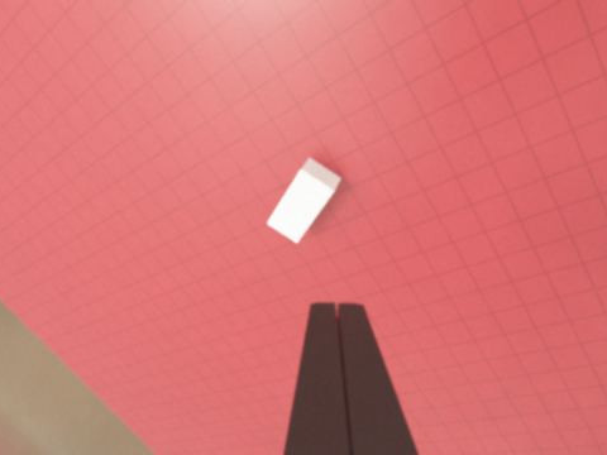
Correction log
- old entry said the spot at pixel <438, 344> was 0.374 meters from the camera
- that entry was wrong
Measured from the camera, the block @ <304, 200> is 0.225 meters away.
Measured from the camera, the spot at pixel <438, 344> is 0.27 meters away.
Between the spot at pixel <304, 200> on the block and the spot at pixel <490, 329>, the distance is 0.126 meters.
